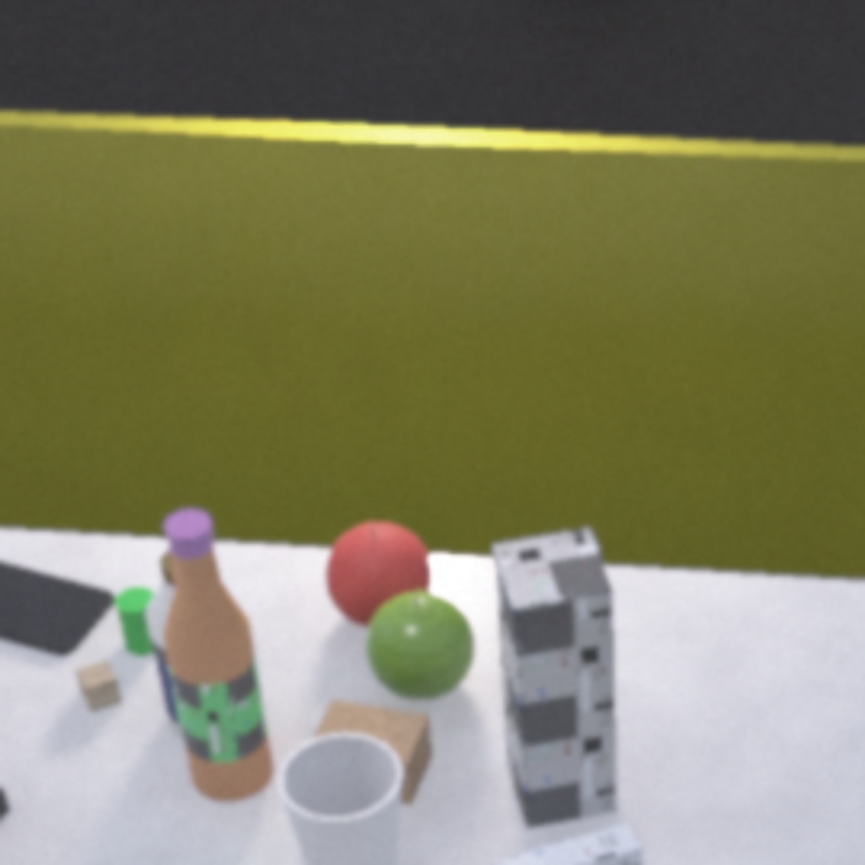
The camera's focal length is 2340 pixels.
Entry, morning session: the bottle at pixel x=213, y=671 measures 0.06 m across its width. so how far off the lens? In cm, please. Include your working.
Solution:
Real span = 6.0 cm (from the question)
Opposite edges: (167, 662), (253, 648)
Span in pixels = √((253 − 167)² + (662 − 648)²) = 87 px
Depth = focal length × real span / span in pixels = 2340 × 6.0 / 87 = 161.4 cm
